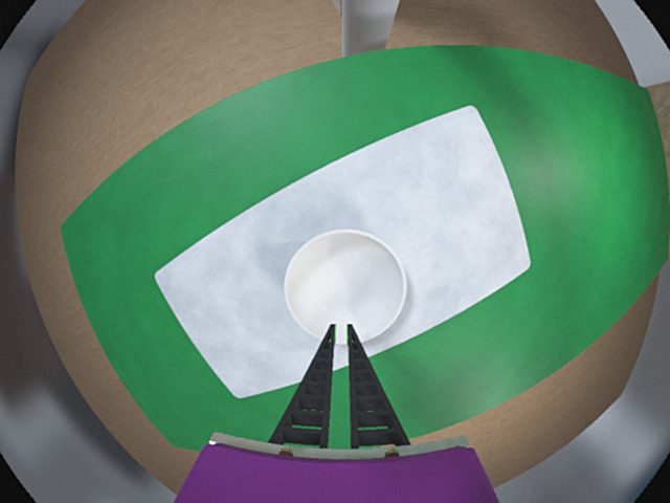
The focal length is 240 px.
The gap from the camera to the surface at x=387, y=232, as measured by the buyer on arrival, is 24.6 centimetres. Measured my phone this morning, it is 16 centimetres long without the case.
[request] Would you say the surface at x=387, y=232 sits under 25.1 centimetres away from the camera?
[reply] yep
